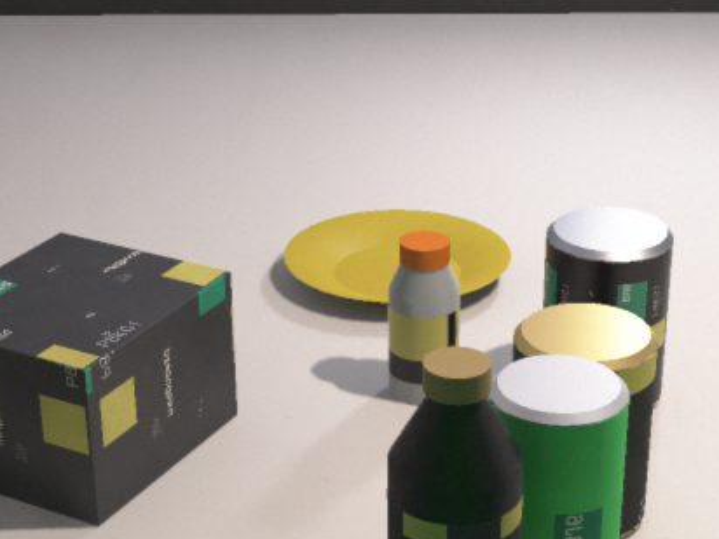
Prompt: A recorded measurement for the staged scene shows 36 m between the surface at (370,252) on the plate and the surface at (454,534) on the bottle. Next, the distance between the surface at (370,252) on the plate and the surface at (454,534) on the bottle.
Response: About 0.505 m, going by the photo. Is 36 m a typo?

